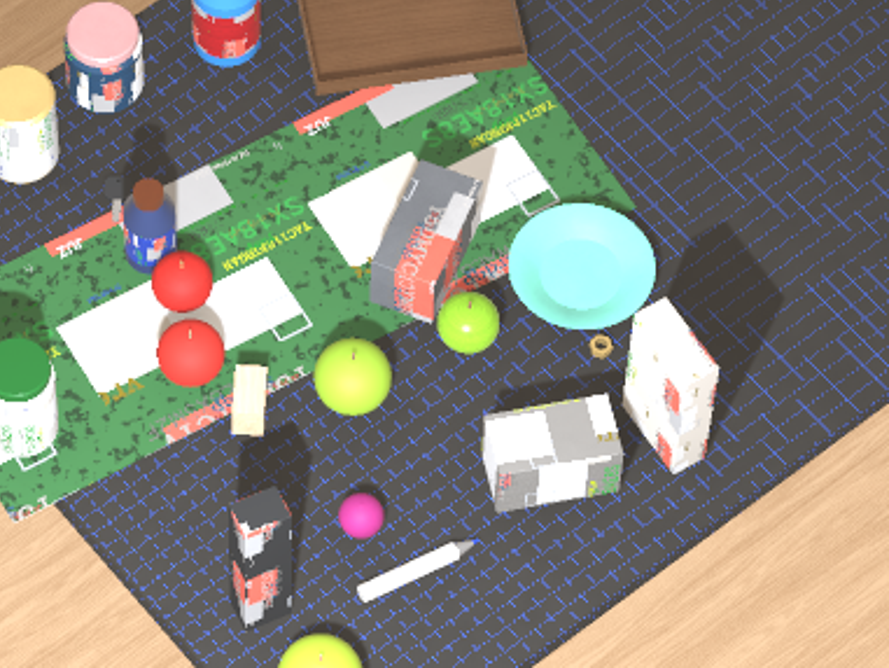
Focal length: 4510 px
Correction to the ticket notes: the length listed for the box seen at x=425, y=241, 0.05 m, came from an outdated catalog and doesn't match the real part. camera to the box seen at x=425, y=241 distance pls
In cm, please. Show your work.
Actual size ~ 14.5 cm
Endpoints: (394, 309), (457, 173)
Apparent size = sqrt((457 - 394)**2 + (309 - 173)**2) = 150 px
Depth = focal length * actual size / apparent size = 4510 * 14.5 / 150 = 436.0 cm
